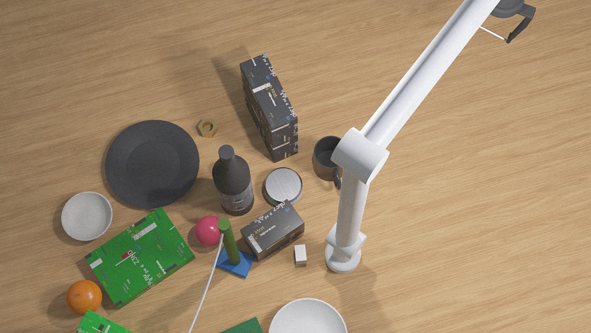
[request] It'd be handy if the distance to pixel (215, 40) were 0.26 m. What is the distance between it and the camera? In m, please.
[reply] 2 m
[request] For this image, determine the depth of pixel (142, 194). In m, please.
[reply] 1.87 m
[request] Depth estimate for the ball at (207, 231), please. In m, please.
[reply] 1.78 m
